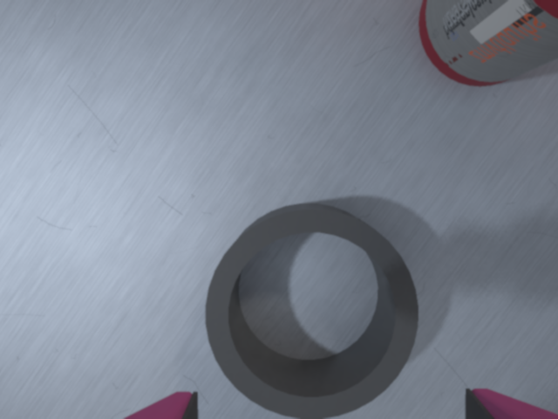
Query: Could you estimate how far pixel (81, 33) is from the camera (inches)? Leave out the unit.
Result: 10.9
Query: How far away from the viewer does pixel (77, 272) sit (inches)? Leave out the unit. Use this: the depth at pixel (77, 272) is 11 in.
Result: 11
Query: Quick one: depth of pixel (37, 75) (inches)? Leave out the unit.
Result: 10.7
